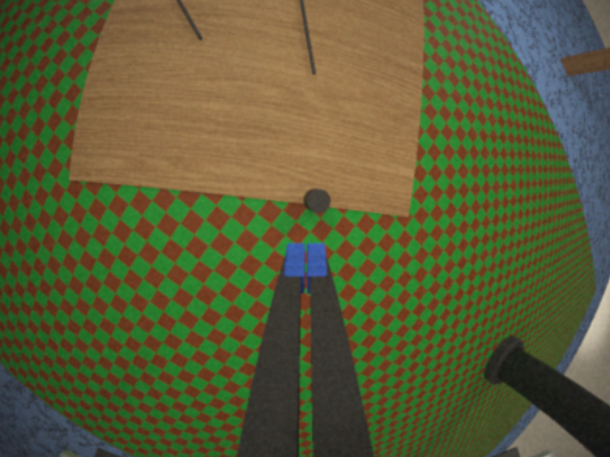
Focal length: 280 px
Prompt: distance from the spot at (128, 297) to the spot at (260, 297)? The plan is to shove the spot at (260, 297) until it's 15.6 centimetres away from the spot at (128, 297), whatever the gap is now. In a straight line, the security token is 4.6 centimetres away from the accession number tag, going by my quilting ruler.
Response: 11.9 centimetres

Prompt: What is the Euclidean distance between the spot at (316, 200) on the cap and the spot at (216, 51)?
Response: 15.1 centimetres

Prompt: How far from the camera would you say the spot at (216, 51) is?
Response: 18.8 centimetres

